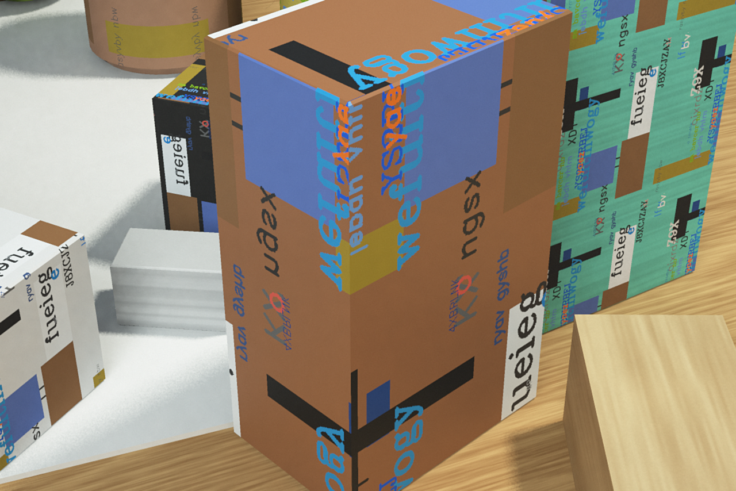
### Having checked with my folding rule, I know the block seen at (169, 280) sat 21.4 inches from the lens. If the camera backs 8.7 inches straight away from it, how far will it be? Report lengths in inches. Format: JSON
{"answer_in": 30.1}

